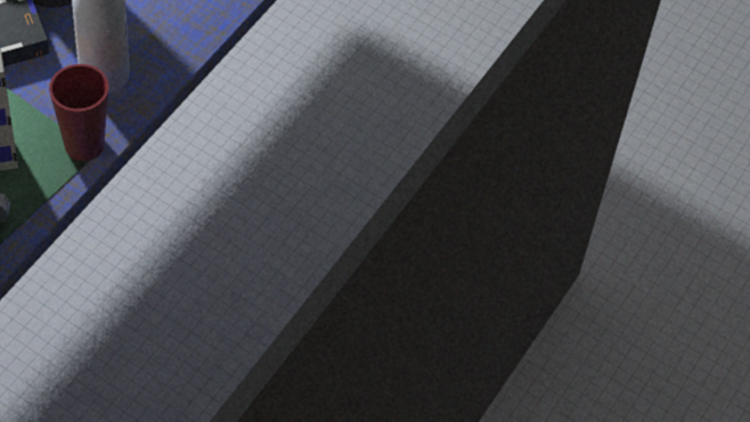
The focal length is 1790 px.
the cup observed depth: 1.97 metres
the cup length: 0.11 metres
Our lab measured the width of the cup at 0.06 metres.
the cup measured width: 0.06 metres
